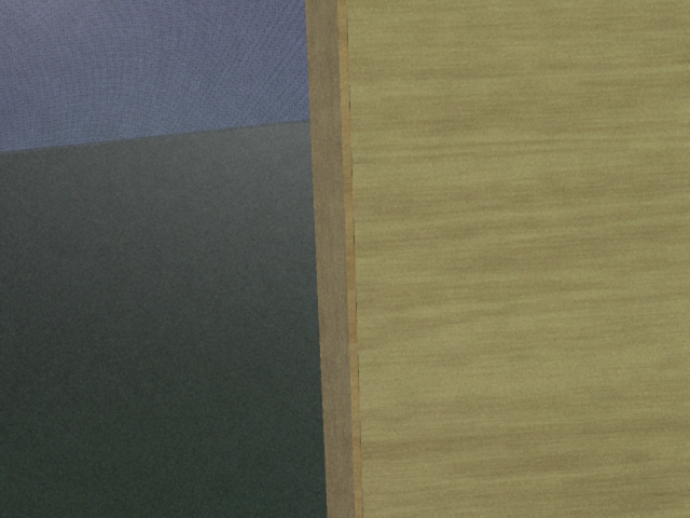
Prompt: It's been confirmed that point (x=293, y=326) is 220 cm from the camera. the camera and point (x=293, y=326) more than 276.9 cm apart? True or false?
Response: False.

